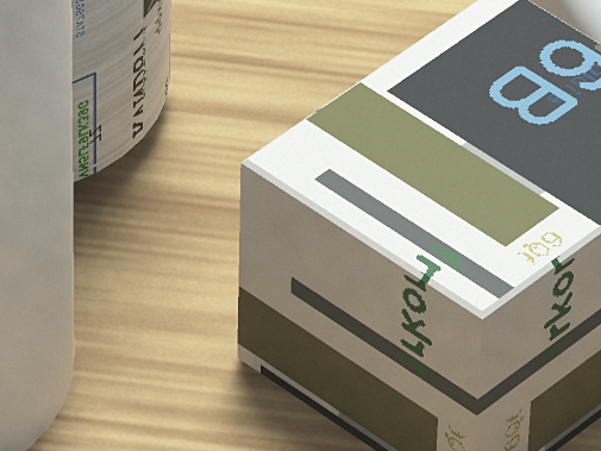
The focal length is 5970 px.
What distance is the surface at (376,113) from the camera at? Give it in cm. 99.1
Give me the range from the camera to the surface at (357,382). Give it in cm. 99
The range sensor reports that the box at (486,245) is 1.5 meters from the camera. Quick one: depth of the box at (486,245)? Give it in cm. 150
